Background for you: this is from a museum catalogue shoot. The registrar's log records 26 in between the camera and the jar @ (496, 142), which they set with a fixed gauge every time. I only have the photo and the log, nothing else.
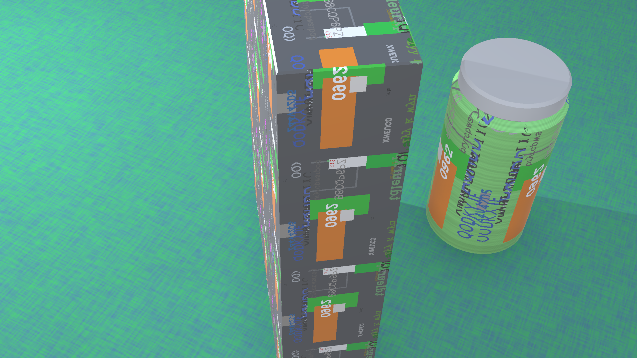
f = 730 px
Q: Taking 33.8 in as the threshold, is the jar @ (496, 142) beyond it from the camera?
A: no
